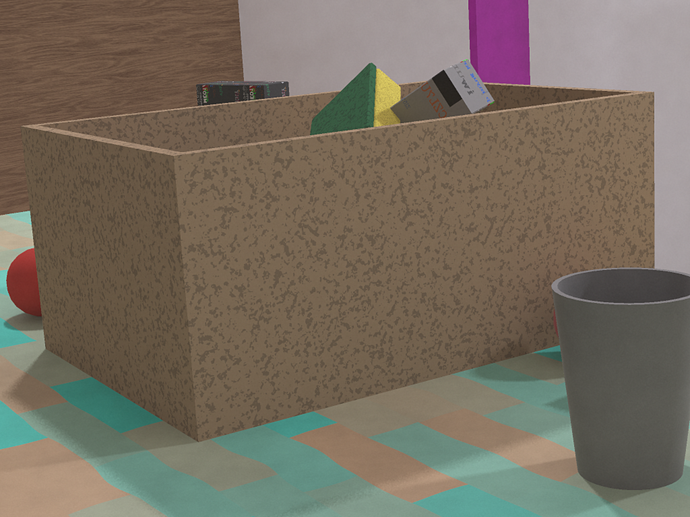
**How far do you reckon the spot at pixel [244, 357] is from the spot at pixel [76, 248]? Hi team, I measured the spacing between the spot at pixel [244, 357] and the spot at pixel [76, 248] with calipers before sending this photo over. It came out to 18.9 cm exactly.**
18.9 cm.

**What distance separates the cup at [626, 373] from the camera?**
About 64.1 cm.

